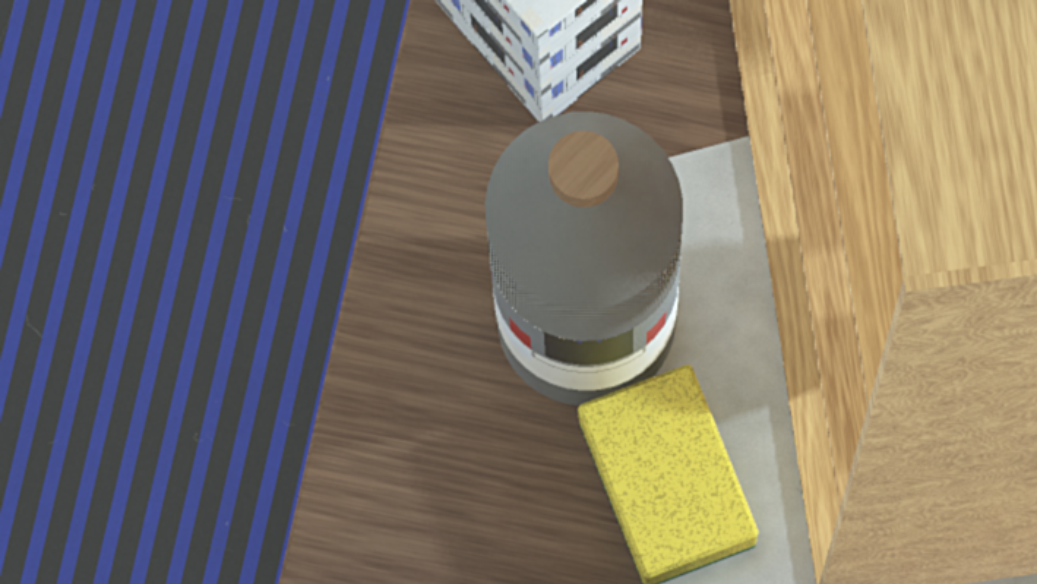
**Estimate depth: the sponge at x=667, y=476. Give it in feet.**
7.6 feet.

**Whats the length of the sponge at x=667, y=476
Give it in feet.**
0.3 feet.

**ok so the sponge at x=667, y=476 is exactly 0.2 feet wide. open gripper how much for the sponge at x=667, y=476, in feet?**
0.2 feet.

